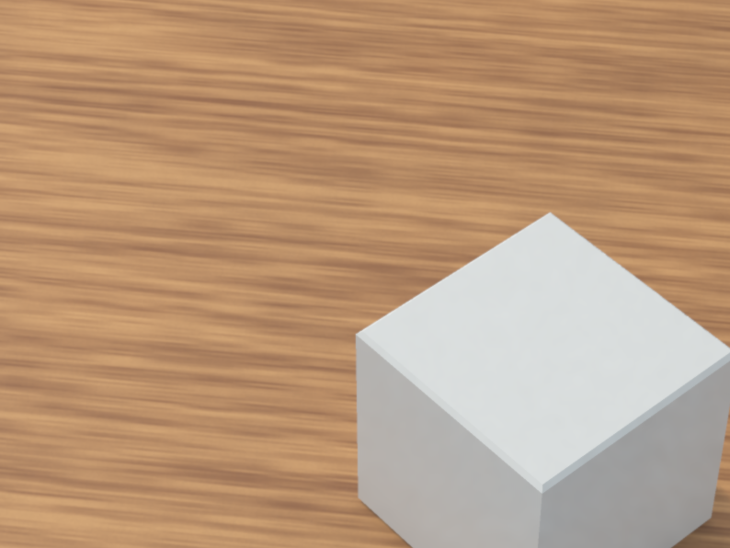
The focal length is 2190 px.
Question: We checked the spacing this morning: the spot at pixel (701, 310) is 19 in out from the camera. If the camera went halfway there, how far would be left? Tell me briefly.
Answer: That would be 9.5 in.

